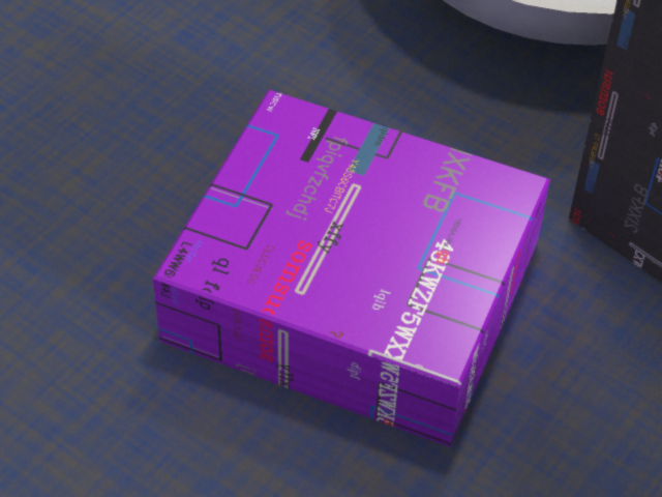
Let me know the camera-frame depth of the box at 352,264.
412 mm
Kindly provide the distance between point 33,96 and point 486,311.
169 mm
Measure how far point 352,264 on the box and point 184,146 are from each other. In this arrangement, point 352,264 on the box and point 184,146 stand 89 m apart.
It looks closer to 89 mm, so I'd double-check that 89 m.
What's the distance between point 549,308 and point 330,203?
70 mm
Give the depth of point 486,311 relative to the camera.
404 mm
